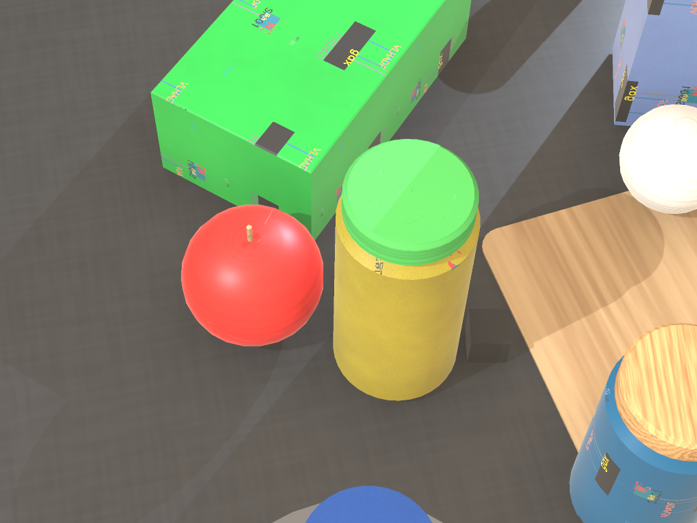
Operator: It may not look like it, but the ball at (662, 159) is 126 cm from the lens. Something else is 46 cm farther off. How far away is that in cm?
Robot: It works out to 172 cm.
